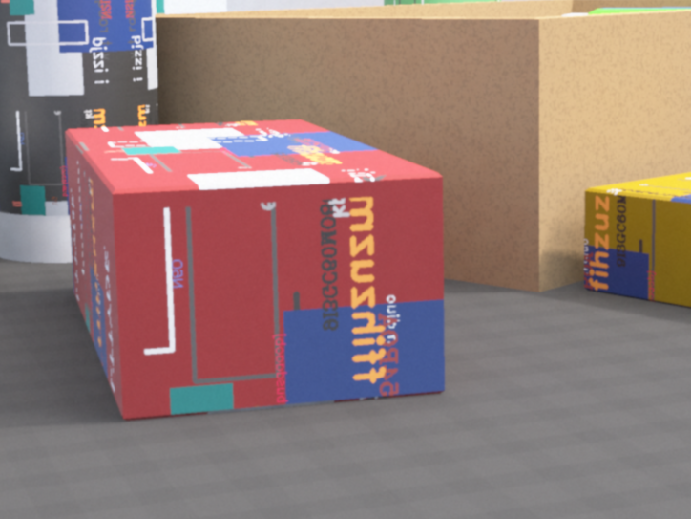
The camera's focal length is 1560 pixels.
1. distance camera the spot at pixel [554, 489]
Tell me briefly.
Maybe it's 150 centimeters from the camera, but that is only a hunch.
26.5 centimeters from the camera.
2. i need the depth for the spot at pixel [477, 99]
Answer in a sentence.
It's roughly 43.6 centimeters from the lens.
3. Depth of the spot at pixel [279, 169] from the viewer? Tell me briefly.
33.1 centimeters from the camera.
